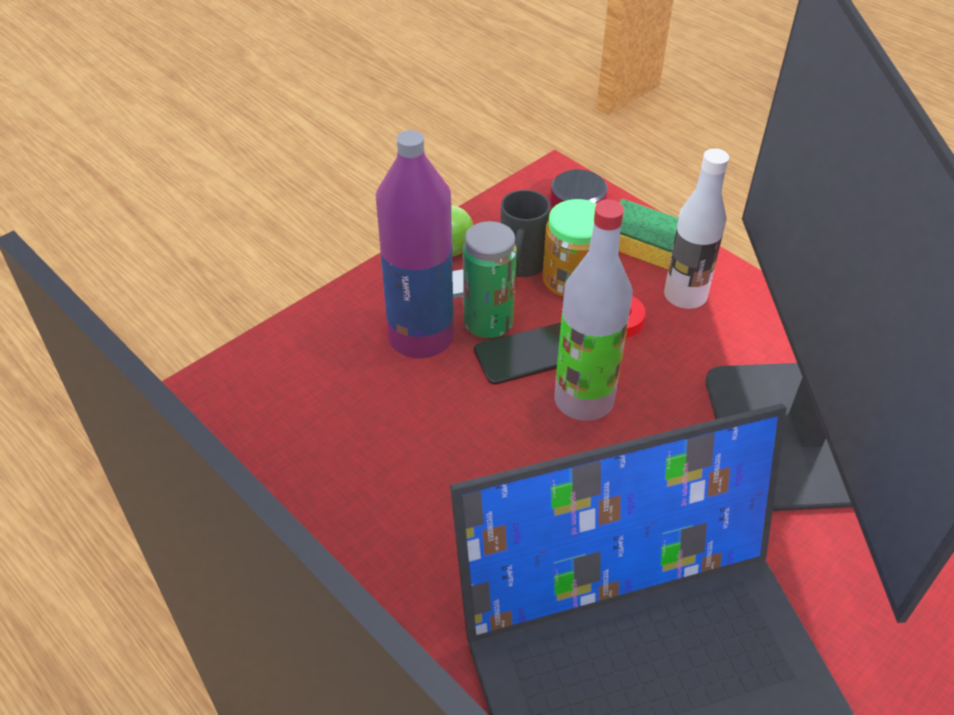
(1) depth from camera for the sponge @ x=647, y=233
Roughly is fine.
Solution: 1.38 metres.
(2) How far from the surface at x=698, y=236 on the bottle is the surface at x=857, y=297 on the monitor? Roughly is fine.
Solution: 0.3 metres.
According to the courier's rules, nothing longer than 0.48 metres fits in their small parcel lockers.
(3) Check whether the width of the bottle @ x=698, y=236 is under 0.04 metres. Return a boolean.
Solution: False
